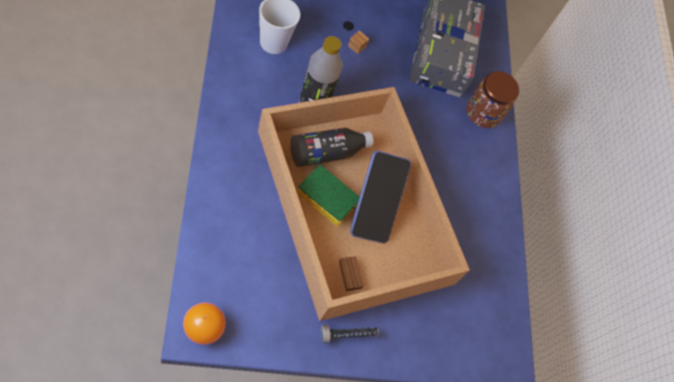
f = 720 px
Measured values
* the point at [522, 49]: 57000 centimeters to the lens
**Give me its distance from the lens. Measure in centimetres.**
About 285.4 centimeters, going by the photo. Is 57000 centimeters a typo?

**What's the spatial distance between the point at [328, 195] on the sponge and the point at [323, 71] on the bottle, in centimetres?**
21.8 centimeters

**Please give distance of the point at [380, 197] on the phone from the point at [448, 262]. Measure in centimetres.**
16.7 centimeters

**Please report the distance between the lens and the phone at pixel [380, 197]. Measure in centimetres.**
127.3 centimeters

